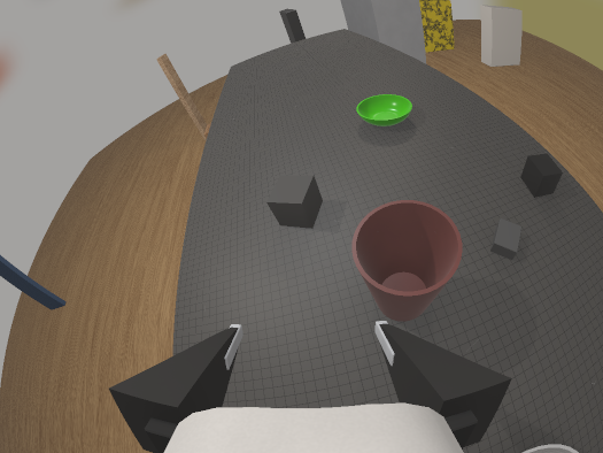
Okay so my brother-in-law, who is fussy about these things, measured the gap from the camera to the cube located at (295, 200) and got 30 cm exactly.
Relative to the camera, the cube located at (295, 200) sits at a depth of 30 cm.
